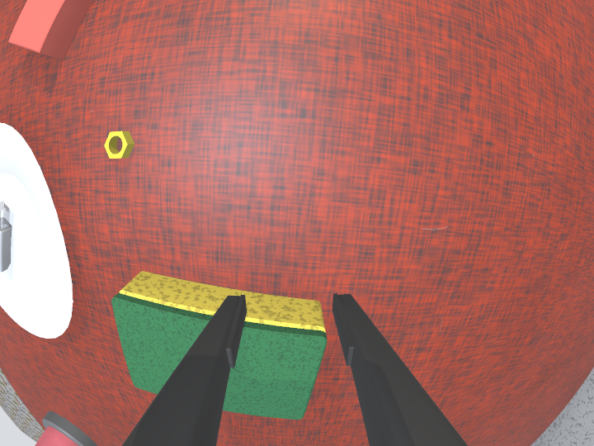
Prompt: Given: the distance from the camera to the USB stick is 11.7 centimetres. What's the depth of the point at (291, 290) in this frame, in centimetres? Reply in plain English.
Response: The distance from the camera to the point at (291, 290) is 13.1 centimetres.

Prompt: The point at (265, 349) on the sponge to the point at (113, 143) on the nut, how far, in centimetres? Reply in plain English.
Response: The distance from the point at (265, 349) on the sponge to the point at (113, 143) on the nut is 11.9 centimetres.

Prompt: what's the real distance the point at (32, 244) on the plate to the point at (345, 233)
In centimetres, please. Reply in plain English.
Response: Straight-line distance, the point at (32, 244) on the plate to the point at (345, 233): 20 centimetres.

